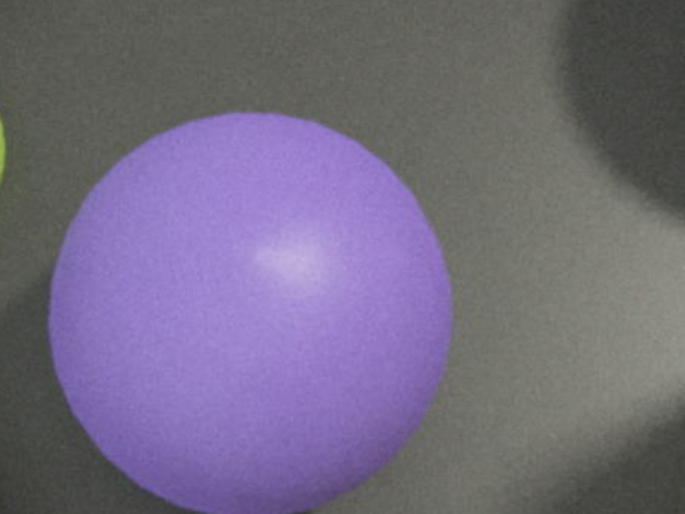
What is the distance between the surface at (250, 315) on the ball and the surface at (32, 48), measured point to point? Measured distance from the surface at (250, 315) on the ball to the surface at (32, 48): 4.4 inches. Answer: 4.4 inches
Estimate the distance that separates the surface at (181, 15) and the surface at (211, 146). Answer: 3.3 inches
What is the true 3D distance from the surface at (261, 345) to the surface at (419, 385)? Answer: 1.2 inches
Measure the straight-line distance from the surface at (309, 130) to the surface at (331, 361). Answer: 1.6 inches
